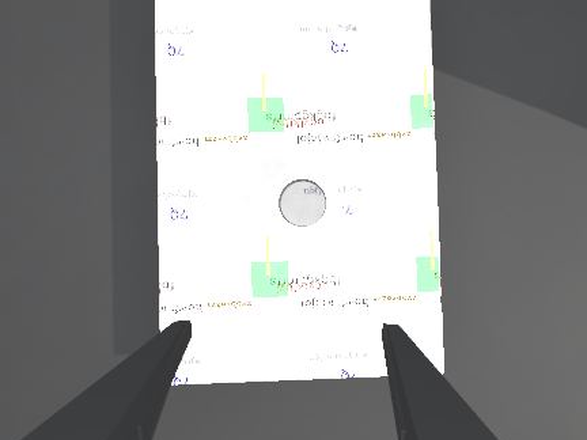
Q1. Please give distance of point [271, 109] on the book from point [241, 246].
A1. 7.8 cm

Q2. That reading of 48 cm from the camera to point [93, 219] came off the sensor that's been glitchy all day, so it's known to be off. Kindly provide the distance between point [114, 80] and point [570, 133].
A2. 27.9 cm

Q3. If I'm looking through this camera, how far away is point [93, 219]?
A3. 31 cm

